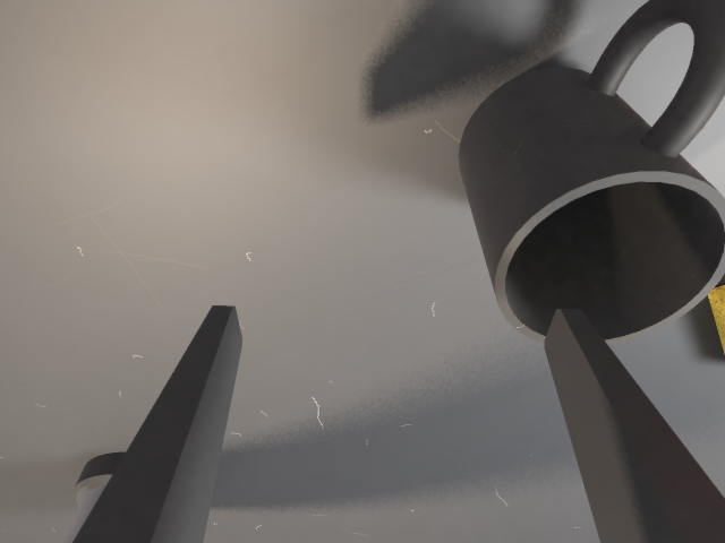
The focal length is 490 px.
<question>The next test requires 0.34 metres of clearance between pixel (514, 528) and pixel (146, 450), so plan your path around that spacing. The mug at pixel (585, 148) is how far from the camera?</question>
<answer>Around 0.135 metres.</answer>
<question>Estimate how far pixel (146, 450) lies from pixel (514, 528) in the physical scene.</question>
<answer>Straight line: 0.432 metres.</answer>
